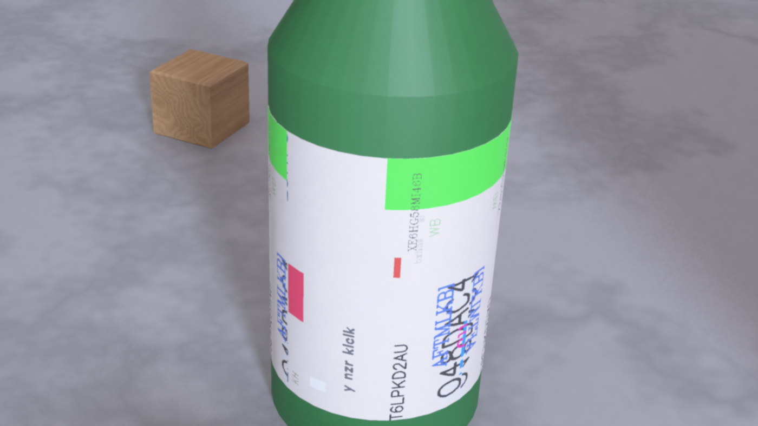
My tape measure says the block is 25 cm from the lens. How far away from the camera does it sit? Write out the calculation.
Distance ≈ 25.0 cm (as stated)
Answer: 25.0 cm
